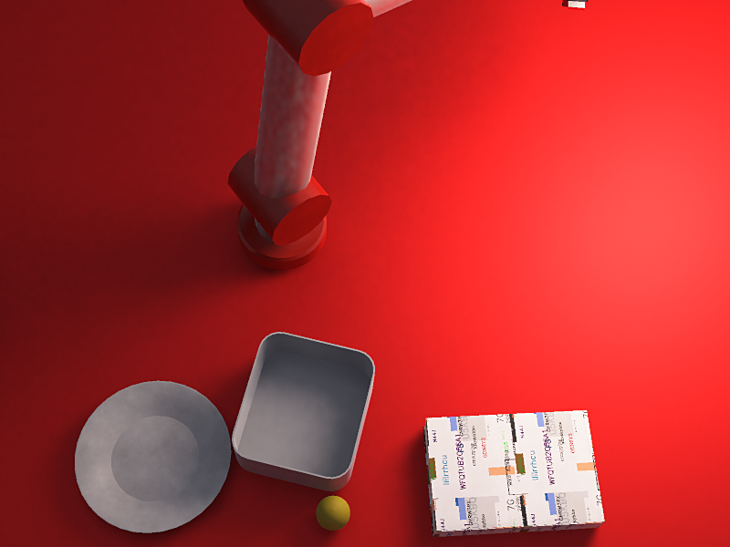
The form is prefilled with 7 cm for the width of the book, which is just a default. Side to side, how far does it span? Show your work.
Distance: about 127.6 cm
Edges: (510, 414), (517, 531)
Size in the image = sqrt((517 - 510)^2 + (531 - 414)^2) = 117 px
Focal length: about 1000 px
True size = distance * size in the image / focal length = 127.6 * 117 / 1000 = 14.9 cm
